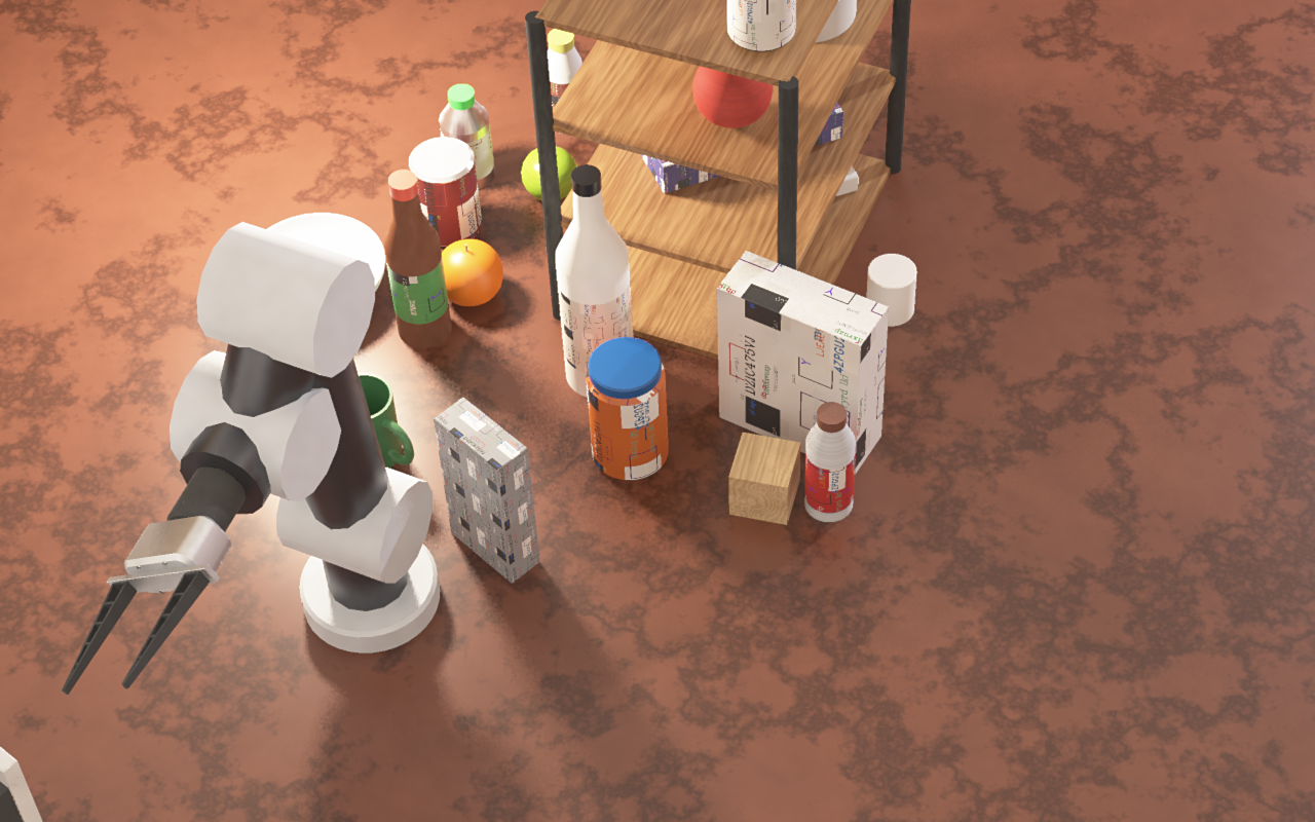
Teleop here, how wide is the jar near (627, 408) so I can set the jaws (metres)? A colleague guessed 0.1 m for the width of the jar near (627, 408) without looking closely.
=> 0.08 m or so.
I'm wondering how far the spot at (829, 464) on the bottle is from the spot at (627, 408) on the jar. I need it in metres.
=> Around 0.21 m, point to point.
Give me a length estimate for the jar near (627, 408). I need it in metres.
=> It measures roughly 0.16 m.
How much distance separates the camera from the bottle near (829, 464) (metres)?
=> Depth: 2.53 m.
